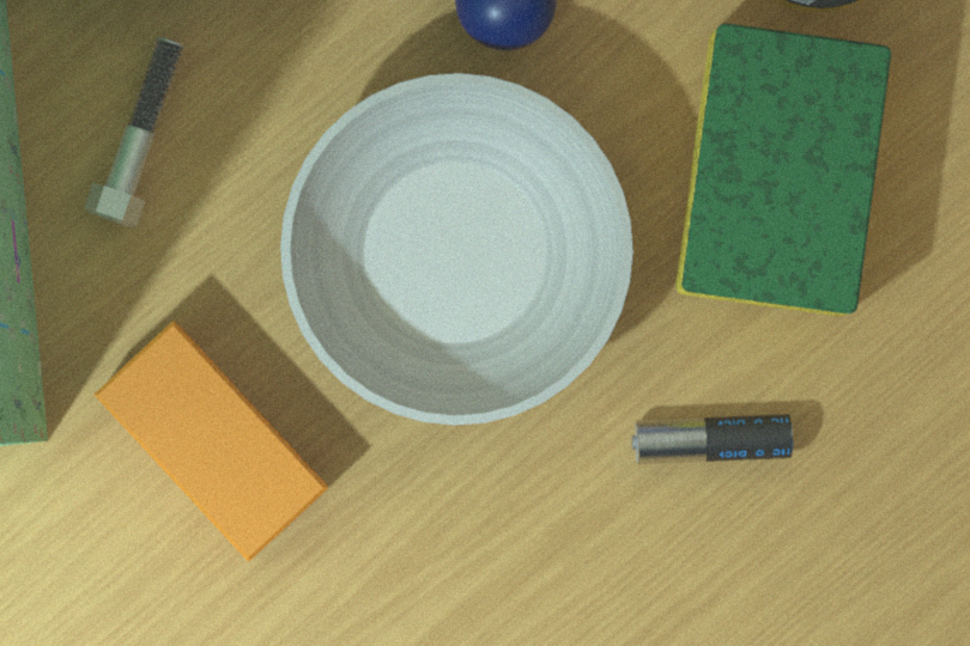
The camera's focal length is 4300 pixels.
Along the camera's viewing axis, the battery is 1.38 m out.
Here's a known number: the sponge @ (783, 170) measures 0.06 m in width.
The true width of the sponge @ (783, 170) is 0.06 m.
